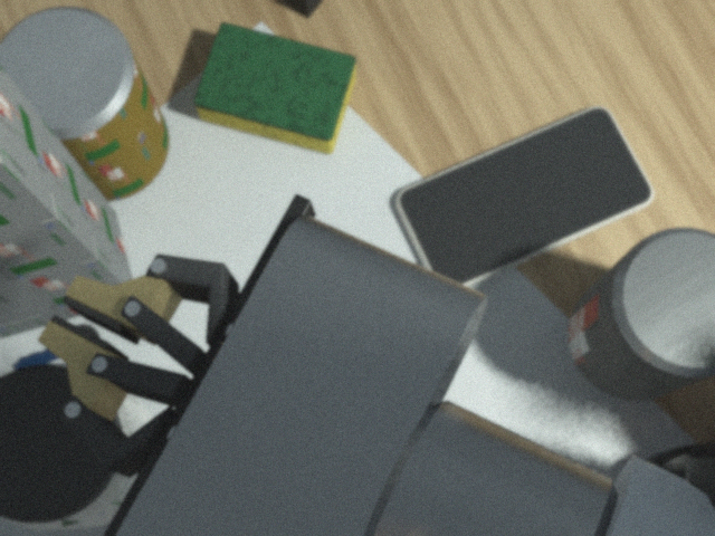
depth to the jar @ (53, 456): 46.4 centimeters
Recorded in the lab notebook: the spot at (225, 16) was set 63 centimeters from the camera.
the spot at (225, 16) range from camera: 63 centimeters
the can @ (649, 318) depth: 47.1 centimeters
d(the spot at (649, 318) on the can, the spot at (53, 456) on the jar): 28.9 centimeters
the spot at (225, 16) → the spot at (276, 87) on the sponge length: 7.8 centimeters
